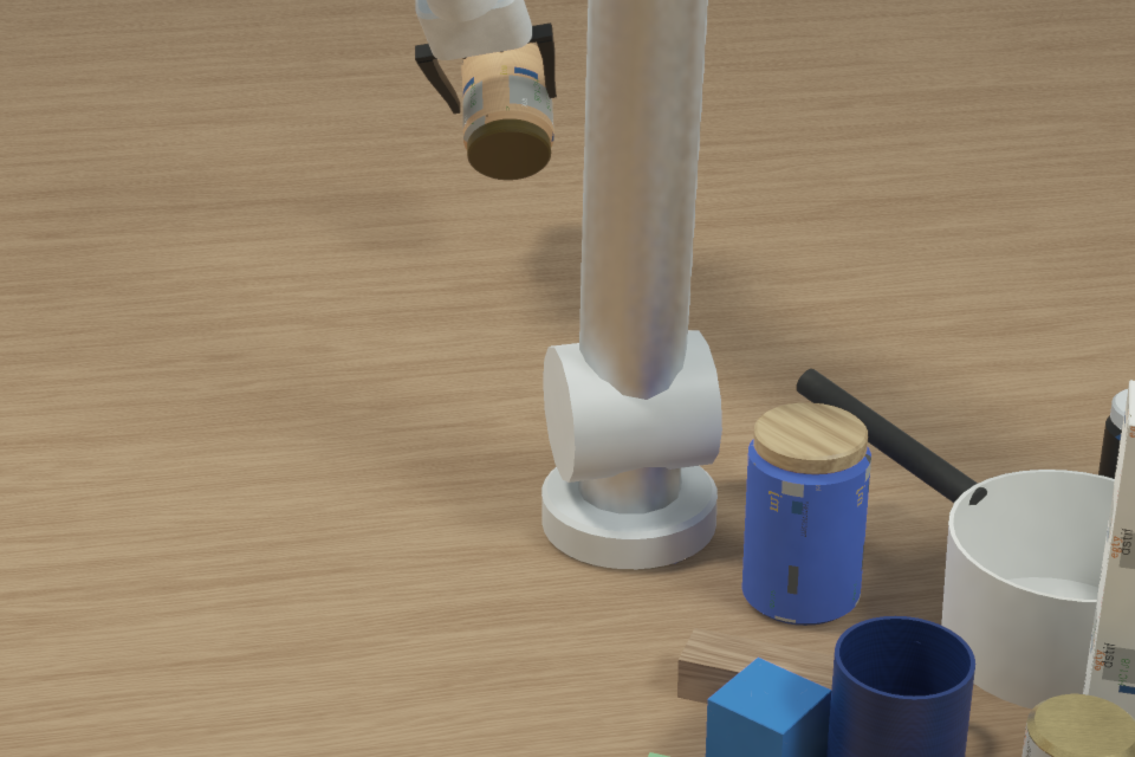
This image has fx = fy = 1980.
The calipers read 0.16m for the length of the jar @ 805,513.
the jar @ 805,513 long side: 0.16m.
